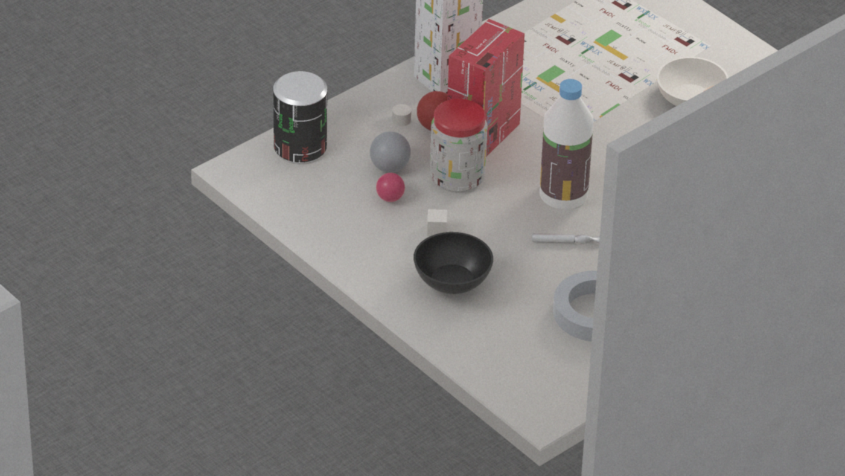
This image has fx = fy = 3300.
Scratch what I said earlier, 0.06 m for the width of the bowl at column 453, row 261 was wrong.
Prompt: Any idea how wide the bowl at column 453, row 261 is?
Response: ~0.1 m

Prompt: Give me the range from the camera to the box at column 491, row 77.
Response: ~4.5 m

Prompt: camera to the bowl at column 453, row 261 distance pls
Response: ~4.41 m

